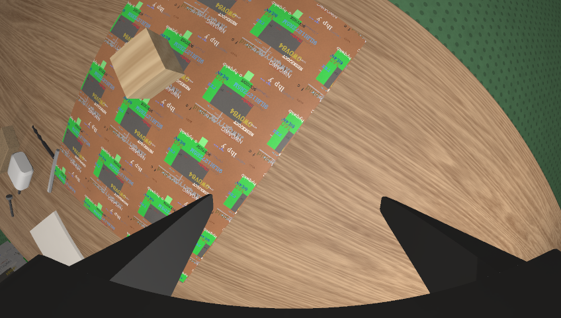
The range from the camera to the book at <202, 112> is 15.3 centimetres.
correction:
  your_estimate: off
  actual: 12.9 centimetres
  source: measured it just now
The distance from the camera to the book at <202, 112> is 12.9 centimetres.
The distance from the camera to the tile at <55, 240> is 16.5 centimetres.
